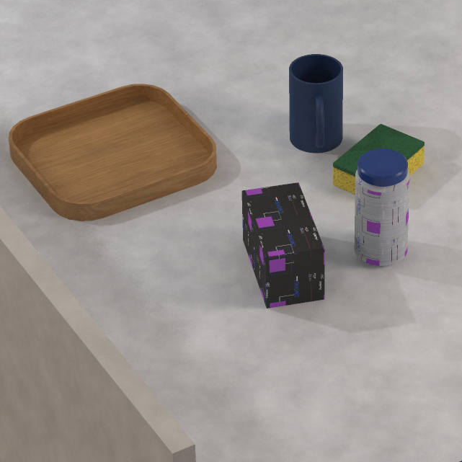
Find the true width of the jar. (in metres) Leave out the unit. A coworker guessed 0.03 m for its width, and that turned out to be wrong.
0.06
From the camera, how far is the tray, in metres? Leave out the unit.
2.87
